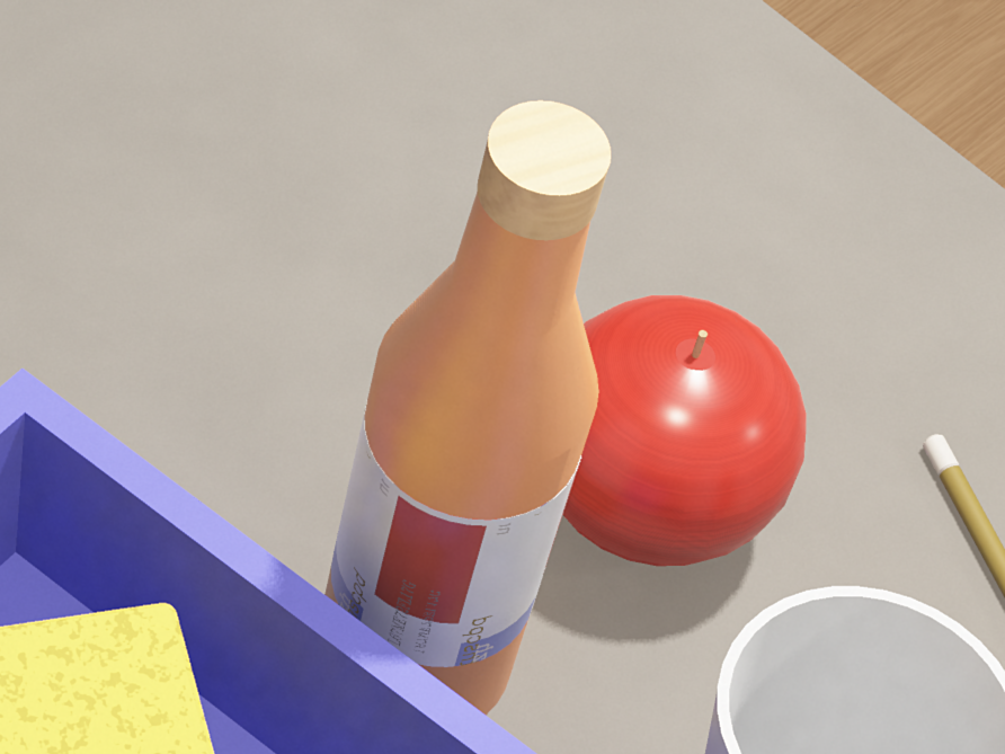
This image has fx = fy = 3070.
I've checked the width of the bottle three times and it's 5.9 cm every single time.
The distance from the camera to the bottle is 79.5 cm.
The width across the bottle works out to 5.9 cm.
